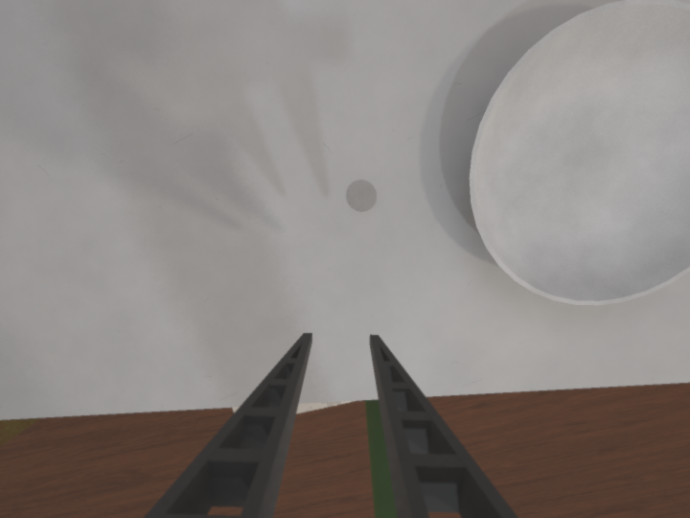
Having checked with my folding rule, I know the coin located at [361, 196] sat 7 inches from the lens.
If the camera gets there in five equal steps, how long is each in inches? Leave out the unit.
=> 1.4
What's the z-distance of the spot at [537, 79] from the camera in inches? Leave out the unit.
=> 5.9
